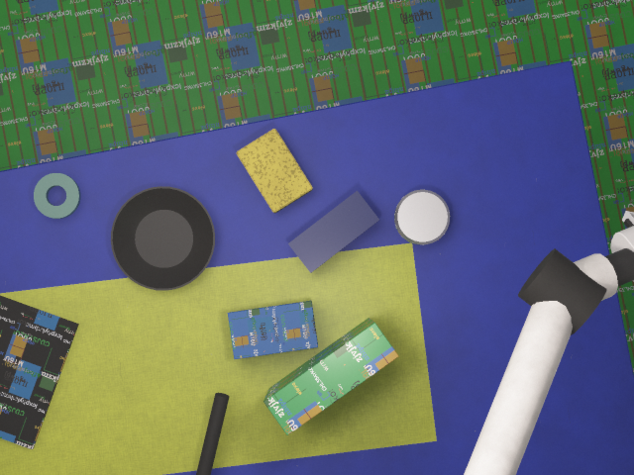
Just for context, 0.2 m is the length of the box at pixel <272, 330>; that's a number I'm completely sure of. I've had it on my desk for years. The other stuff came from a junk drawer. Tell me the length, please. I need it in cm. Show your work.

Actual size = 20.0 cm (as stated)
So the length is 20.0 cm.
